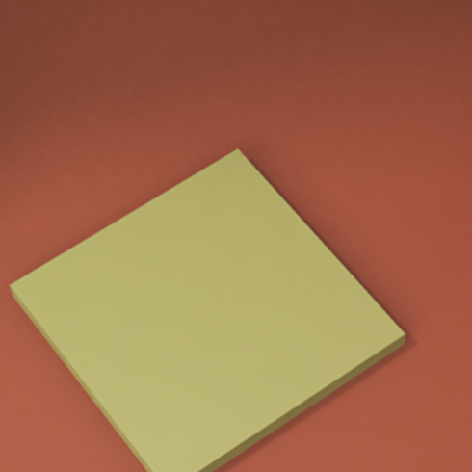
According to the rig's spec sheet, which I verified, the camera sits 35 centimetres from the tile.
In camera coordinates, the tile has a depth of 35 centimetres.
